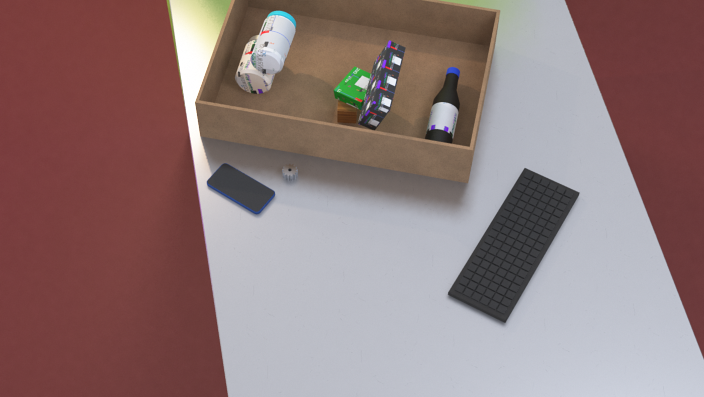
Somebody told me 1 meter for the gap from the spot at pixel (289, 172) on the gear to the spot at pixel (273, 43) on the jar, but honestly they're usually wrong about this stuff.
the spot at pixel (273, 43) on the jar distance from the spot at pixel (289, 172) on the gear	0.3 meters
